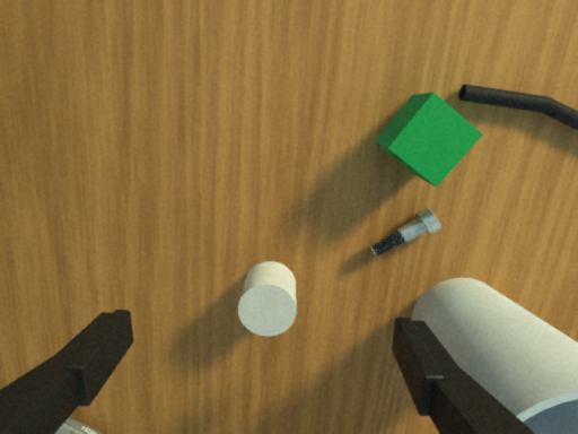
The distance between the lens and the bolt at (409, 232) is 7 inches.
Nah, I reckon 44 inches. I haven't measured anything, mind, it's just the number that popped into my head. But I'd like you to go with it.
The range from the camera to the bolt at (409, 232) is 7 inches.
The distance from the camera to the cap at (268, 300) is 7 inches.
